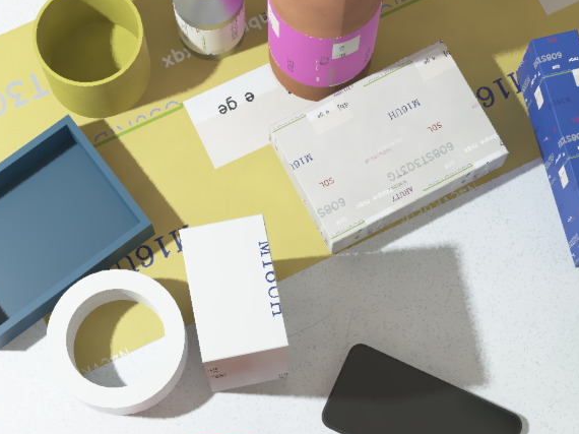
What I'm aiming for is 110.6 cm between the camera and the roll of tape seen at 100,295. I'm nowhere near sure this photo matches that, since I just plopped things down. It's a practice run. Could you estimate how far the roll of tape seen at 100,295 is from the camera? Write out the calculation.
Actual span ≈ 11.1 cm
Opposite edges: (67, 290), (169, 392)
Span in pixels = √((169 - 67)² + (392 - 290)²) = 144 px
Focal length ≈ 1560 px
Depth = focal length × actual span / span in pixels = 1560 × 11.1 / 144 = 120.2 cm
